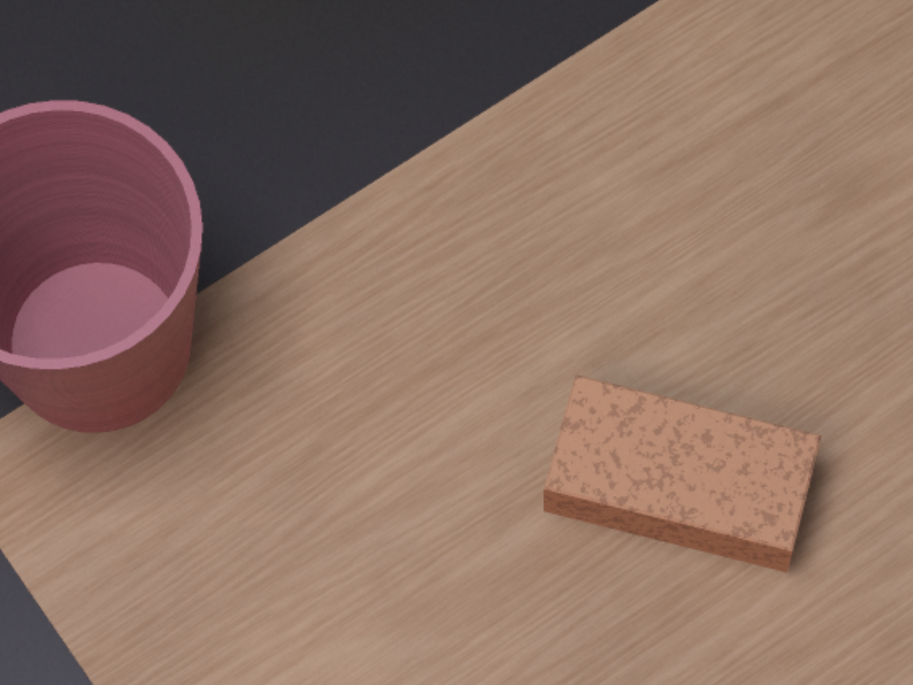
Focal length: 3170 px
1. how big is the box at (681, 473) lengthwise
7.4 cm
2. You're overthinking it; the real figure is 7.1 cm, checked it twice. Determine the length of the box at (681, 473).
7.1 cm
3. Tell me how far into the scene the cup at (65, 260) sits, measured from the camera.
91.4 cm
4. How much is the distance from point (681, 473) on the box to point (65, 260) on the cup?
19 cm
